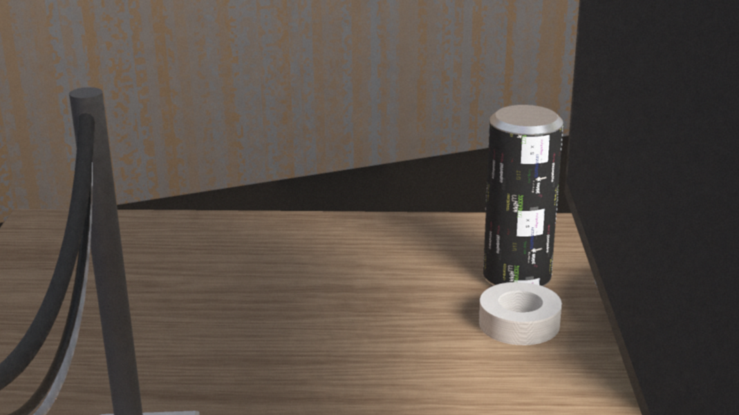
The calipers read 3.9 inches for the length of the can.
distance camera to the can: 25.1 inches
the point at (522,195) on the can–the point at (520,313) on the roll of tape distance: 2.6 inches
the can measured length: 3.9 inches
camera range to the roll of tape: 24.4 inches
